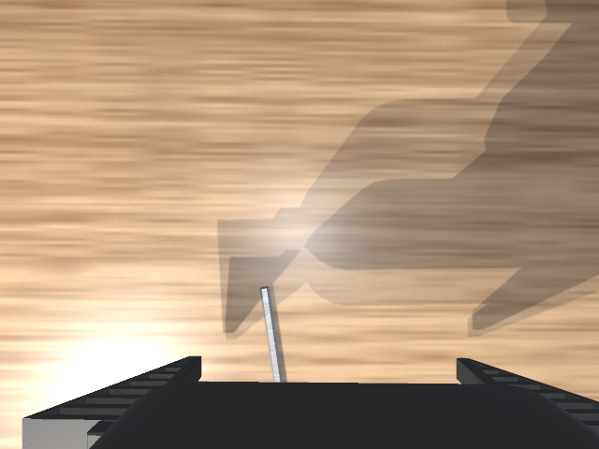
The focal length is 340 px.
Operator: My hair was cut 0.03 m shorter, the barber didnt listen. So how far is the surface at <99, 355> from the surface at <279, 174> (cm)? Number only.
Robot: 12.2
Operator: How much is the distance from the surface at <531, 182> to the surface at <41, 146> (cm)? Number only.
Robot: 23
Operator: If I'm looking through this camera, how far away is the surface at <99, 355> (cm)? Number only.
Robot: 16.1
